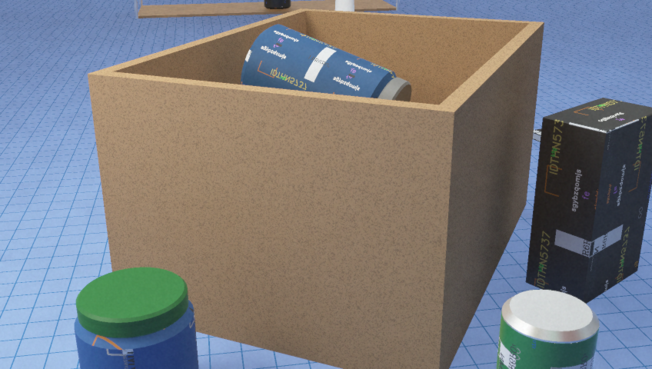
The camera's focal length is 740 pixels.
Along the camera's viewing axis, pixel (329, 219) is 547 mm out.
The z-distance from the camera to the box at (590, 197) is 641 mm.
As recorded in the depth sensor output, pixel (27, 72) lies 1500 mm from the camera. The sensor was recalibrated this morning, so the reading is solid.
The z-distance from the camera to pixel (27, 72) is 1500 mm.
